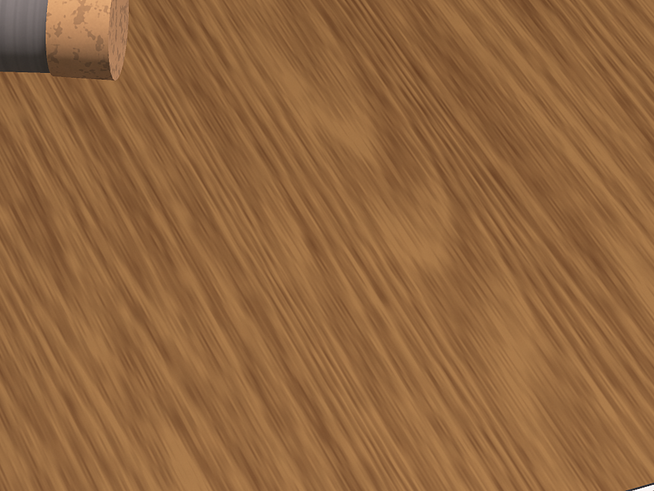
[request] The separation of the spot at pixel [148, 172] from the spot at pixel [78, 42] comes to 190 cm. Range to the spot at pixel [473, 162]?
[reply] 280.6 cm
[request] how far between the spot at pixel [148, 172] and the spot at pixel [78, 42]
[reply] 190 cm
